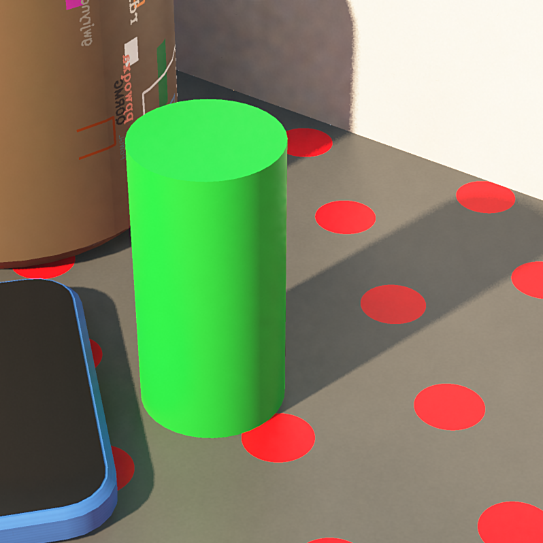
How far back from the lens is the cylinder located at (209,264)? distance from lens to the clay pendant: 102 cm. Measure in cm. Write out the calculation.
True span ~ 6.9 cm
Endpoints: (206, 99), (206, 437)
Span in pixels = 437 - 99 = 338 px
Focal length ~ 1530 px
Depth = focal length * true span / span in pixels = 1530 * 6.9 / 338 = 31.2 cm
